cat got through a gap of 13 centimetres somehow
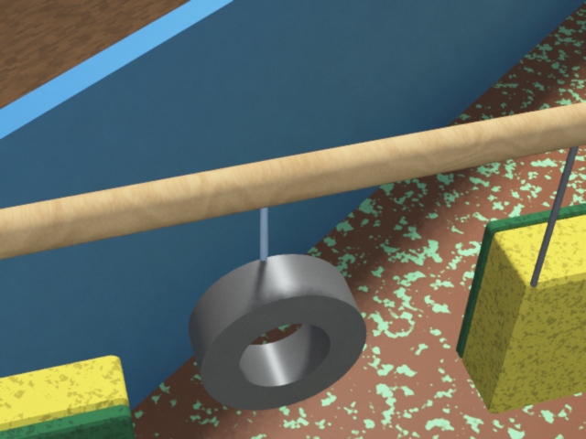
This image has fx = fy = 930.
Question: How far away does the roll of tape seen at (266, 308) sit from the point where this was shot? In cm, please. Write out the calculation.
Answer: True size ~ 5.6 cm
Edge pixels: (195, 358), (357, 304)
Size in pixels = sqrt((357 - 195)**2 + (358 - 304)**2) = 171 px
Depth = focal length * true size / size in pixels = 930 * 5.6 / 171 = 30.5 cm
